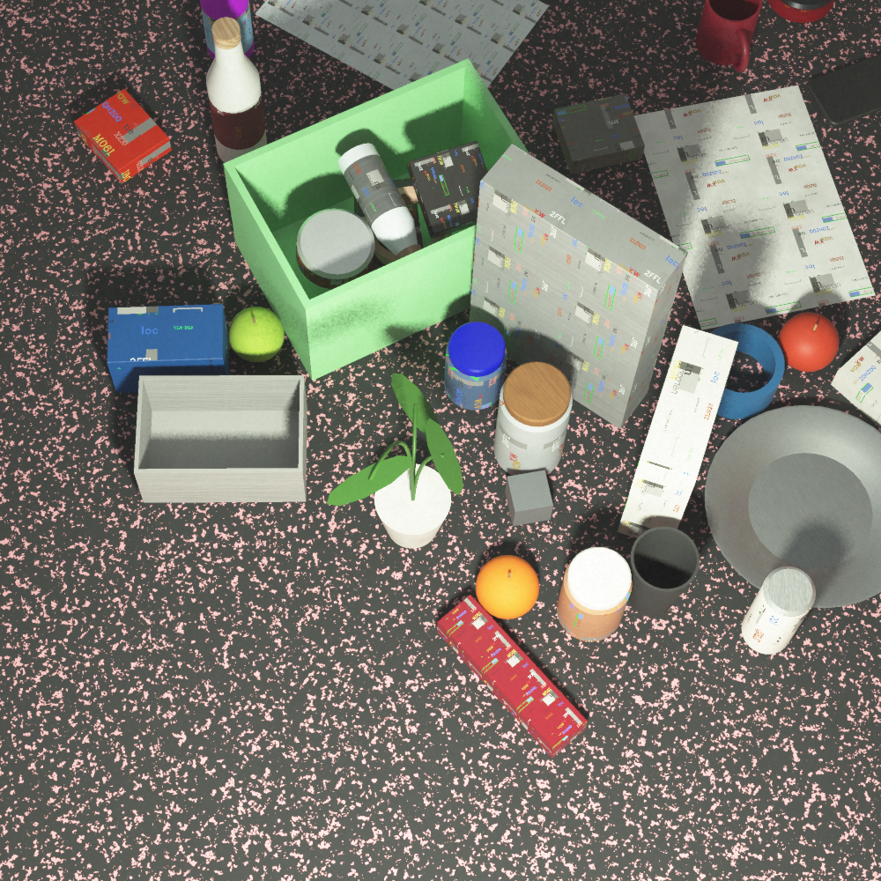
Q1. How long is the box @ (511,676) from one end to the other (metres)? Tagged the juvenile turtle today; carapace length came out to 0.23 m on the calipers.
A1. 0.18 m.

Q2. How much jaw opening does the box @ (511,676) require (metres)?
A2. 0.05 m.

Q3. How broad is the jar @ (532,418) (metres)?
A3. 0.07 m.

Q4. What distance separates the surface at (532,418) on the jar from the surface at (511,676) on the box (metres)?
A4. 0.27 m.

